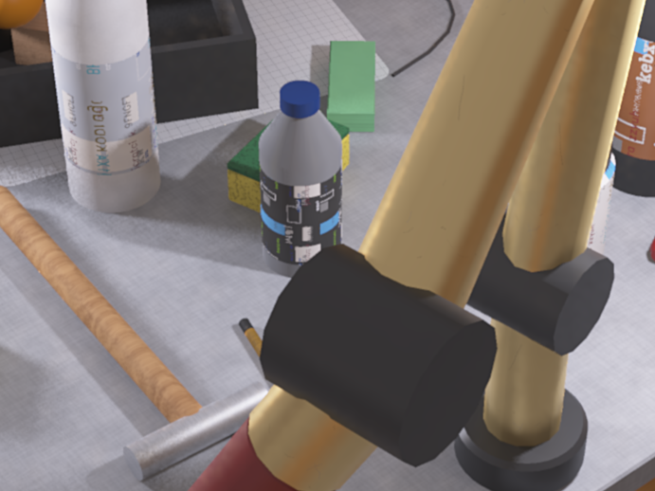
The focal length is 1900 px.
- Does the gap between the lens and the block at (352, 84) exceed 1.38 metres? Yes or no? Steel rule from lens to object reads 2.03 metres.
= yes
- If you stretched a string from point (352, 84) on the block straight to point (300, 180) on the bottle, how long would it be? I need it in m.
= 0.3
